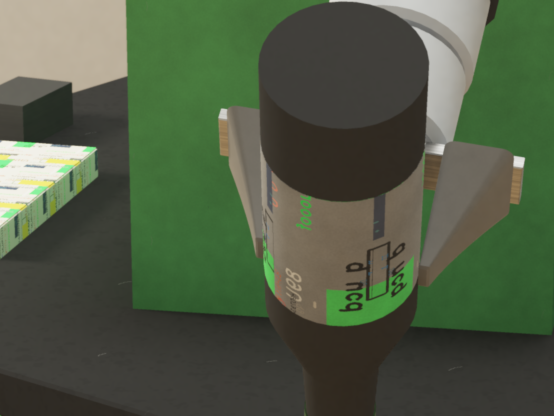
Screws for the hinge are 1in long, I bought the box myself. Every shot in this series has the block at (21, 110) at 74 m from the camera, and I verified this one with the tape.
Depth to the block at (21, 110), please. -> That 74 m doesn't fit this picture. I'd estimate 73.6in.
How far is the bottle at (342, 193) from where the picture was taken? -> 34.4in
